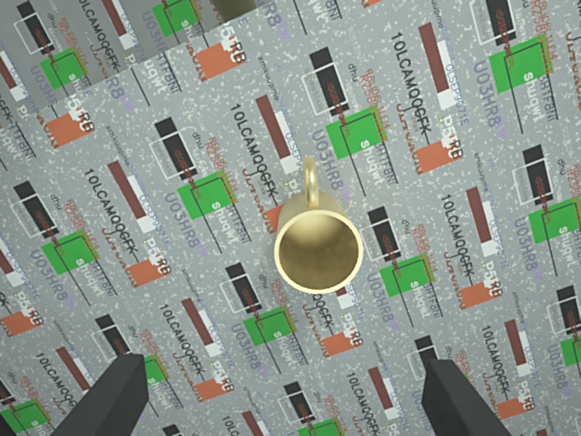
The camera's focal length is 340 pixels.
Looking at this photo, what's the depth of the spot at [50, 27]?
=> 93.5 centimetres.
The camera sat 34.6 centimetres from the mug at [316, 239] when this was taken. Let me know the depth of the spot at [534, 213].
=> 34.3 centimetres.
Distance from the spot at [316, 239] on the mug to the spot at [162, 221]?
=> 15.7 centimetres.
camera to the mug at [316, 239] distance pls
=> 34.6 centimetres.
